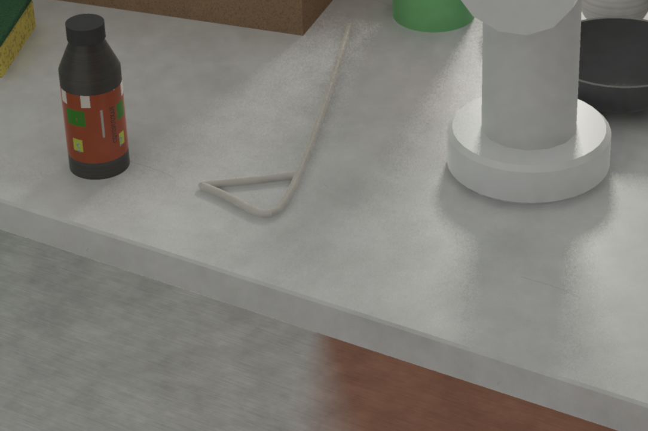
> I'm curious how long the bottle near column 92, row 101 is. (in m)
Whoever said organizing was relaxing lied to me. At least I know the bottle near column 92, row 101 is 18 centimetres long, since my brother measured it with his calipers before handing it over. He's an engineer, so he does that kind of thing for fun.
0.18
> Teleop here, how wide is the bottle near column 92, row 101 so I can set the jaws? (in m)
0.06
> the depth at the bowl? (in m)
2.19
